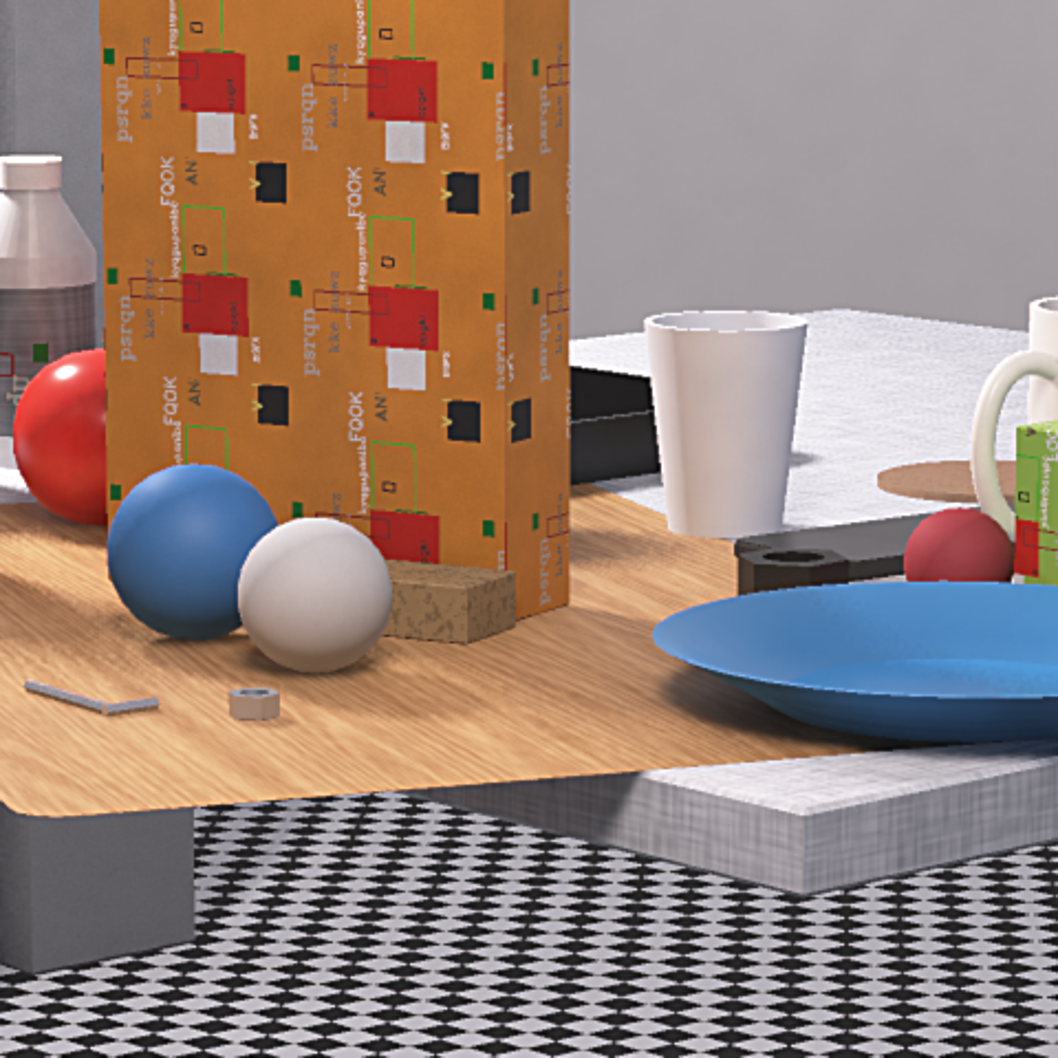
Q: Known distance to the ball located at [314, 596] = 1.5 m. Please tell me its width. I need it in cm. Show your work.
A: Depth = 150.0 cm (from the question)
Opposite edges: (239, 595), (391, 595)
Apparent size = 391 - 239 = 152 px
Focal length ≈ 4840 px
True size = depth · apparent size / focal length = 150.0 · 152 / 4840 = 4.7 cm
